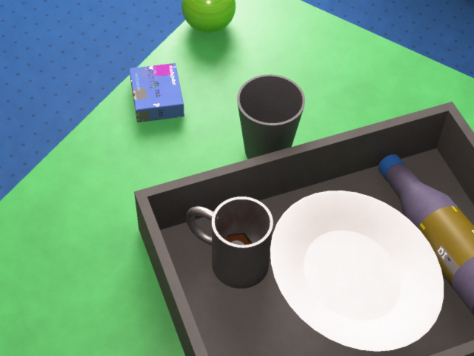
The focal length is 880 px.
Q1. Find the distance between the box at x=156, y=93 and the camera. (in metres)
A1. 1.133 m

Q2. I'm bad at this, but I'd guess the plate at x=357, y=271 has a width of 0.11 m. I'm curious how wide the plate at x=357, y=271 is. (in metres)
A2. 0.19 m

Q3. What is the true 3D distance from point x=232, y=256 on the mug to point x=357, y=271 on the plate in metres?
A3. 0.134 m

